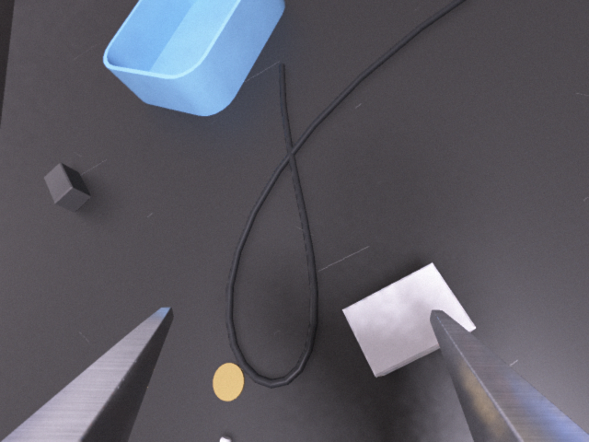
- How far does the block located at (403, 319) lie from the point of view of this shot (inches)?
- It's 7.3 inches away.
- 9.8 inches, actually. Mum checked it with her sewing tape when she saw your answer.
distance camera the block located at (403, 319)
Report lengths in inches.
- The camera is 9.8 inches from the block located at (403, 319).
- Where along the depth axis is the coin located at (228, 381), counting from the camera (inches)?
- 13.2 inches from the camera.
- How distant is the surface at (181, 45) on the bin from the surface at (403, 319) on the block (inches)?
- 21.3 inches
